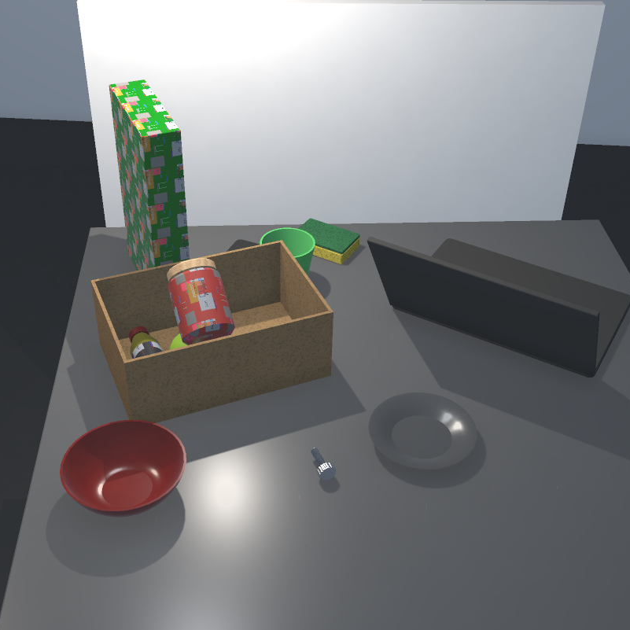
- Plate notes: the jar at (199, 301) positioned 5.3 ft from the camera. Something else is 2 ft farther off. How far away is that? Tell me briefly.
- Going by the figure you gave, it's 7.3 ft.
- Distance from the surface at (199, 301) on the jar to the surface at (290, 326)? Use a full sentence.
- From the surface at (199, 301) on the jar to the surface at (290, 326) it is 0.5 ft.
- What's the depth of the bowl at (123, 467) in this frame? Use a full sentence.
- The distance between the lens and the bowl at (123, 467) is 5 ft.
